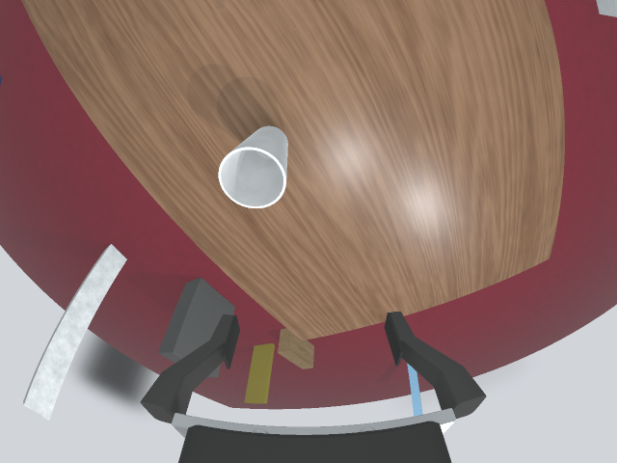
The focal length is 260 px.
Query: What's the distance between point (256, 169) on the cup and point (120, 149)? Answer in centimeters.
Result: 27.1 centimetres
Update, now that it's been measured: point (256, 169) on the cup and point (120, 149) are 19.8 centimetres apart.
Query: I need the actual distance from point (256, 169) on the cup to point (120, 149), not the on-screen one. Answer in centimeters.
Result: 19.8 centimetres
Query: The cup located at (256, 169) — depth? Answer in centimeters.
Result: 25.4 centimetres
